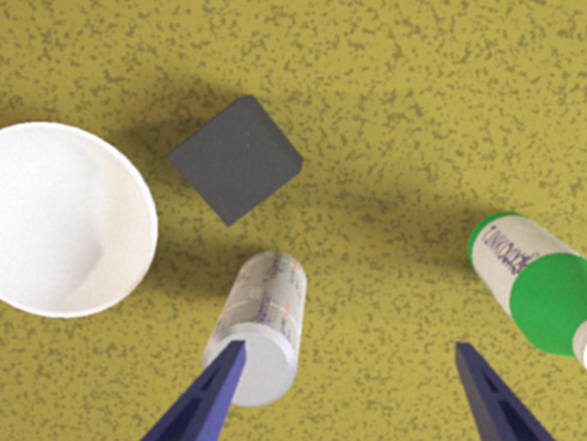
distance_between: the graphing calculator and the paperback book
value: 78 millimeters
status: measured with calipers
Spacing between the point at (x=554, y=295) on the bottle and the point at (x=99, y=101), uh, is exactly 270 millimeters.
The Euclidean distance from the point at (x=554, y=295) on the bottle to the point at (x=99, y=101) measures 270 millimeters.
